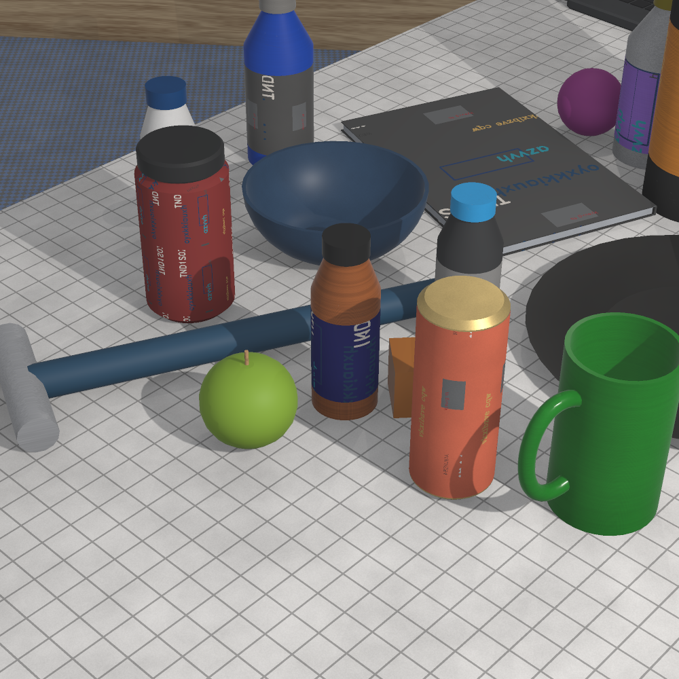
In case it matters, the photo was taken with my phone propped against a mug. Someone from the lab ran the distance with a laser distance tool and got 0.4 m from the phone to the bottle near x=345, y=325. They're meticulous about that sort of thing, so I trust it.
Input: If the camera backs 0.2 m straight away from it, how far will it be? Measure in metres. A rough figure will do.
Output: 0.6 m
